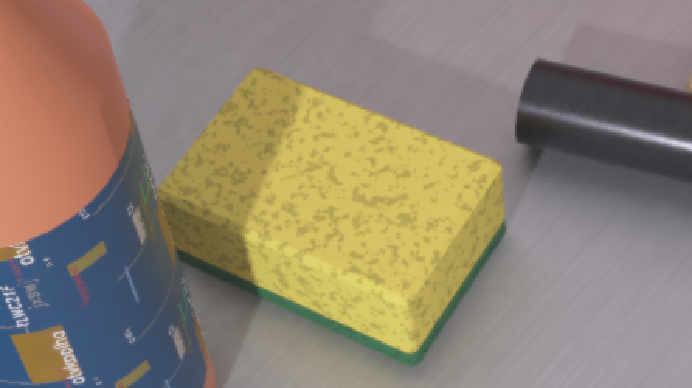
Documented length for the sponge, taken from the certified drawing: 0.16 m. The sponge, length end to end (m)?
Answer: 0.16 m
